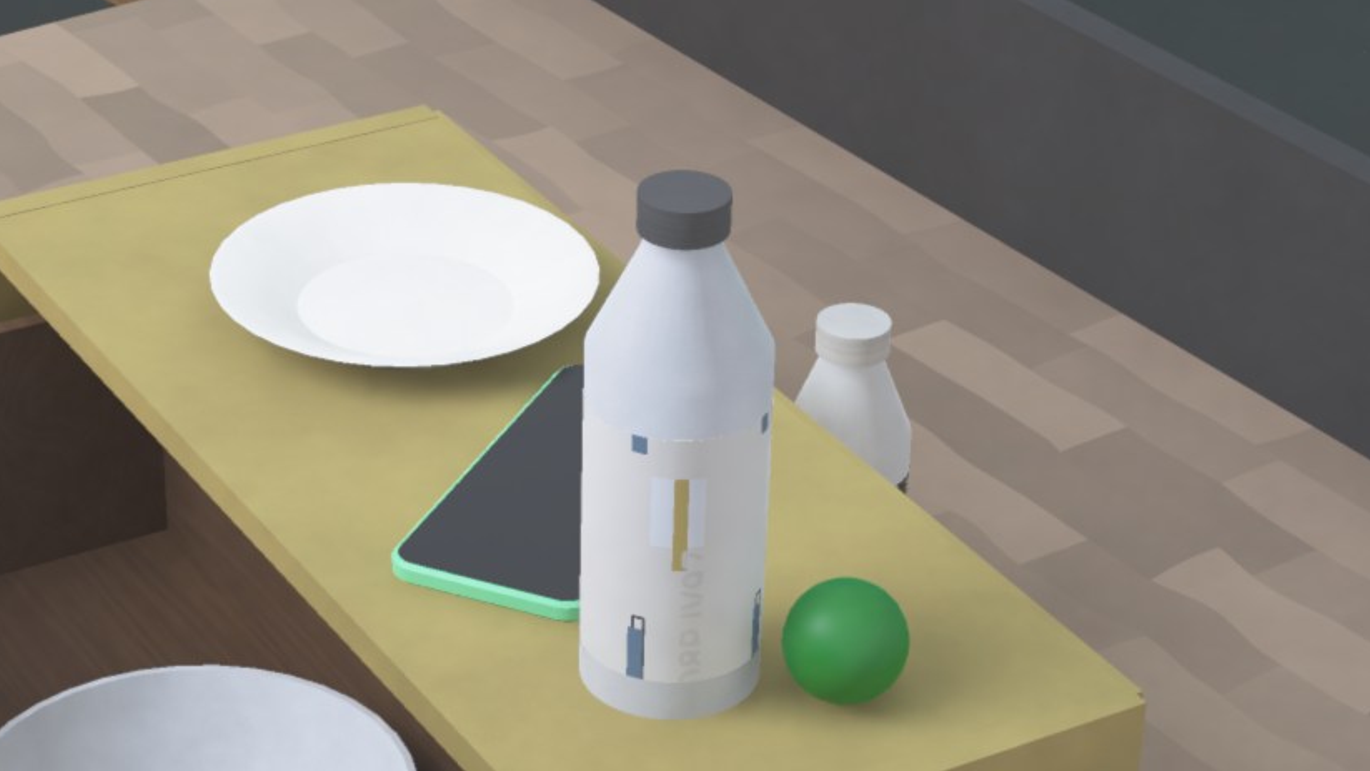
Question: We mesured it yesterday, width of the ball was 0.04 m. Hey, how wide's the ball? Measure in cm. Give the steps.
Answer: Actual size ≈ 4.0 cm (given)
No estimate is needed, so the answer is 4.0 cm.
